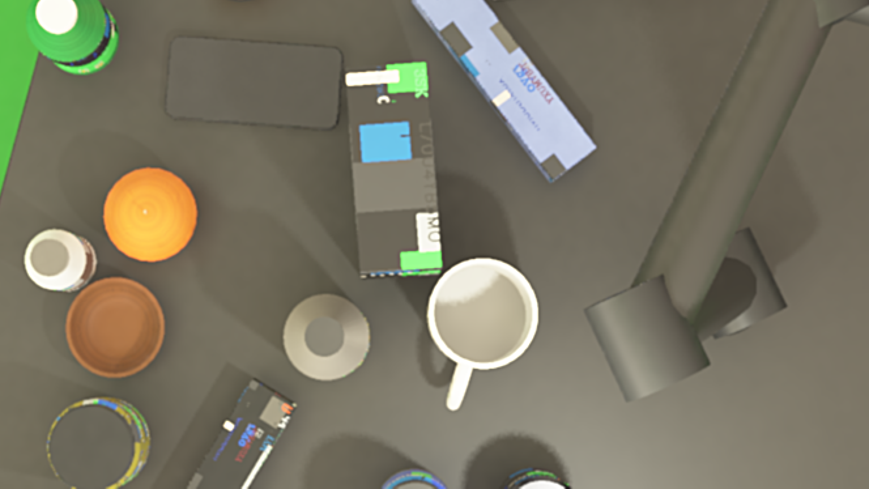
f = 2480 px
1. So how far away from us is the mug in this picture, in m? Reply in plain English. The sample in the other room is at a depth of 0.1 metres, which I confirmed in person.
The camera is separated from the mug by 2.03 metres.
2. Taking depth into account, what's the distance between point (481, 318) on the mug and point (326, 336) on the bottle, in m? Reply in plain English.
Straight-line distance, point (481, 318) on the mug to point (326, 336) on the bottle: 0.21 metres.
